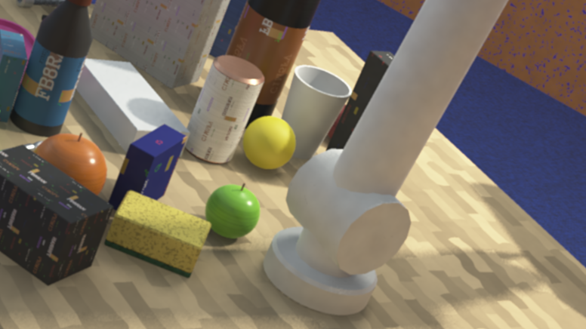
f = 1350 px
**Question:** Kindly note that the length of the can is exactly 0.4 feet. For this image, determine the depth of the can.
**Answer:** 4.9 feet

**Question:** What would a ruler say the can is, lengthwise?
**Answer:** 0.4 feet

